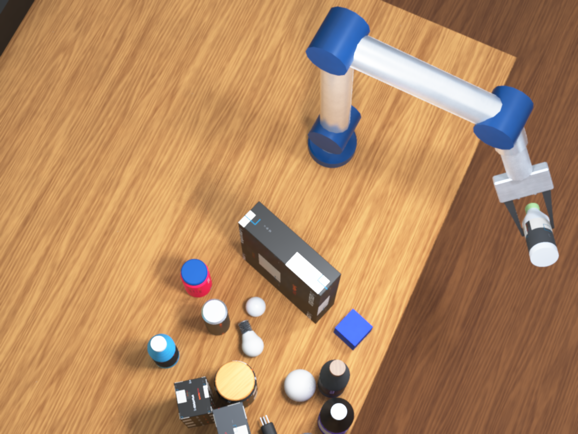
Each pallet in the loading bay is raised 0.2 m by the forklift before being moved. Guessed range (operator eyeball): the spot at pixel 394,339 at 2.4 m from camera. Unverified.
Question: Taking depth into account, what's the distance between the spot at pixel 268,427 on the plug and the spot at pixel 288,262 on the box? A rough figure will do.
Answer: about 0.4 m

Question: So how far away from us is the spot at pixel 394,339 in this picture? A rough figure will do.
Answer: about 2.9 m

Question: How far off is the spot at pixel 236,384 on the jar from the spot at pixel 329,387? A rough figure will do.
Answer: about 0.2 m

